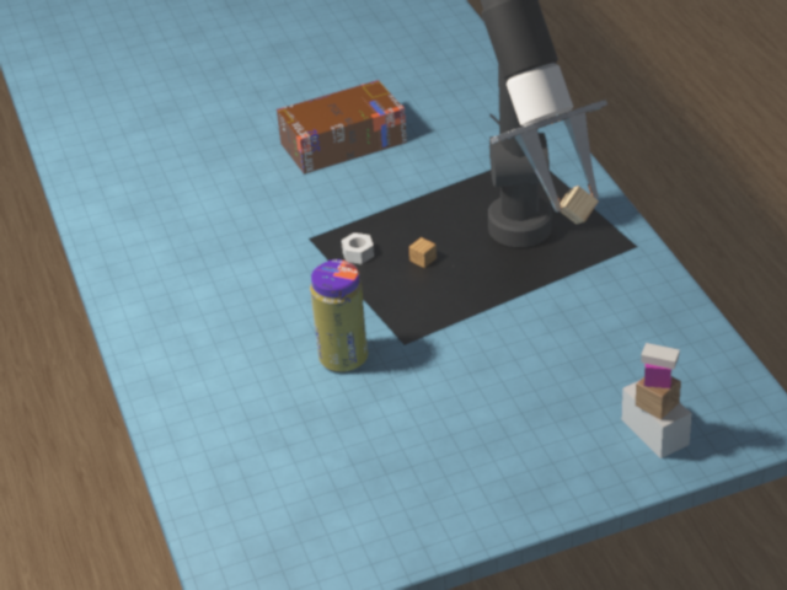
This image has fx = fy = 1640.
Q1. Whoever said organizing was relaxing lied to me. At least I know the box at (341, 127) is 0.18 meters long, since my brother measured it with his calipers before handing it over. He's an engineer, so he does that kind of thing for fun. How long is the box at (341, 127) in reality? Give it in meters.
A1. 0.18 meters

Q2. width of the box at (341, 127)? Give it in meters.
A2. Approximately 0.1 meters

